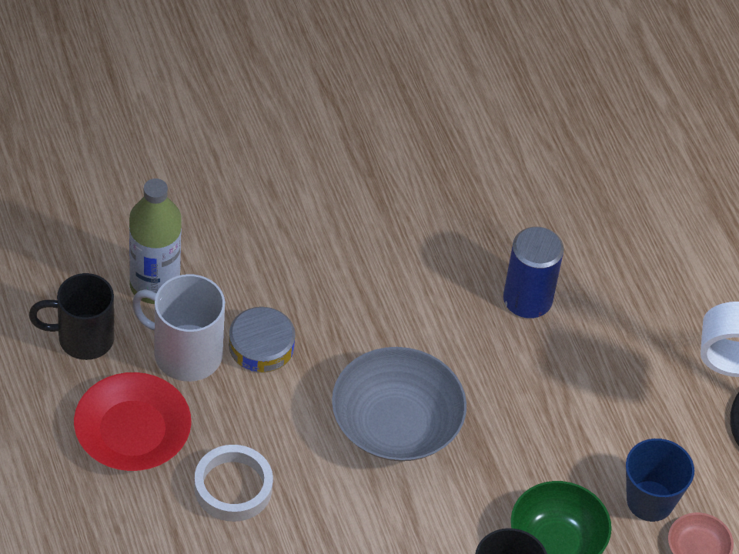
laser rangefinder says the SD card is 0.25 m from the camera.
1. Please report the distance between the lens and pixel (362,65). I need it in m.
3.83 m
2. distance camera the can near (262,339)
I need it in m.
3.5 m
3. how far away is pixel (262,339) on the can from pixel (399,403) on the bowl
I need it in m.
0.19 m
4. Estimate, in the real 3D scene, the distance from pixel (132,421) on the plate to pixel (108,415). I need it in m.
0.03 m
